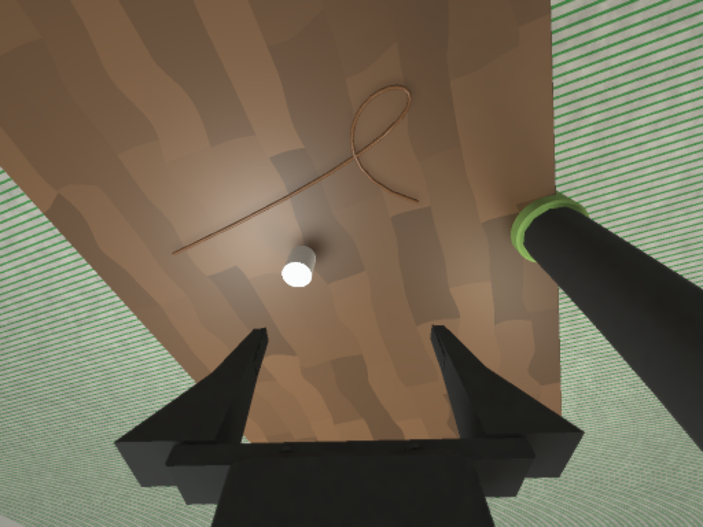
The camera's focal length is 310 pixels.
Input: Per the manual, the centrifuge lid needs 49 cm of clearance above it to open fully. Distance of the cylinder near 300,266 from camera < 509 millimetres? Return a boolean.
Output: true
